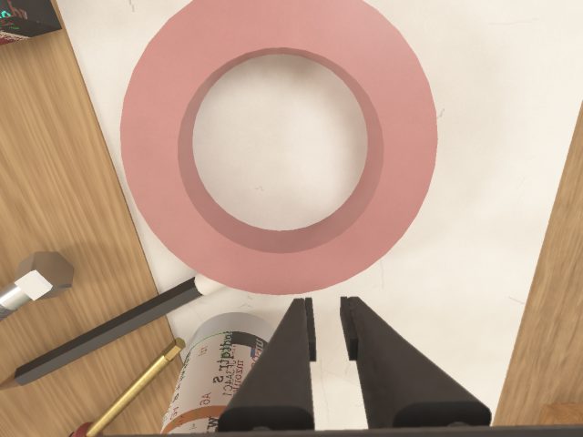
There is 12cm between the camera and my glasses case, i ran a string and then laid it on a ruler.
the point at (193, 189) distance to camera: 14cm
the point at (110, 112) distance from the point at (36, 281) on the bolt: 8cm
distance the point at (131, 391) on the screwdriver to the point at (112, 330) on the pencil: 4cm
